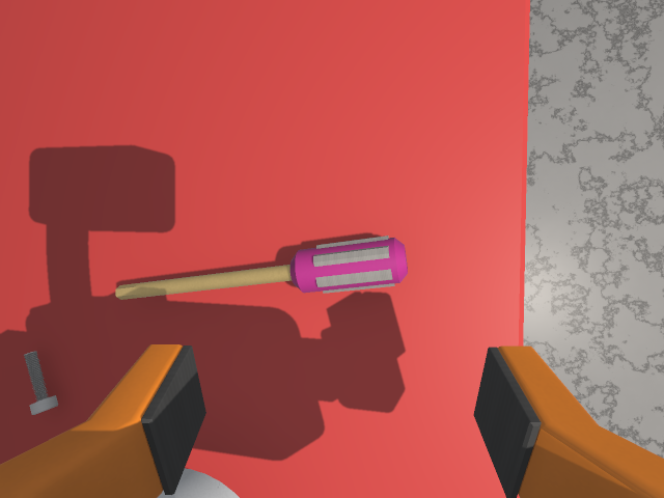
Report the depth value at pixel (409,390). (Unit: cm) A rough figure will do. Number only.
13
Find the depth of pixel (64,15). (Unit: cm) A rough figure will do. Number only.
18
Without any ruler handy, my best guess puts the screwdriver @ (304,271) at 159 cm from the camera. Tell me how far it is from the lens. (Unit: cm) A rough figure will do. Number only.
13
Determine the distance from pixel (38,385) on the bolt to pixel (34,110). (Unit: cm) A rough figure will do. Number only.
13
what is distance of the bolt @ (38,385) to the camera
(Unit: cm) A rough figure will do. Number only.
16
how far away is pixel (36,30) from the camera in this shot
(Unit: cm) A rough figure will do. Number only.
18
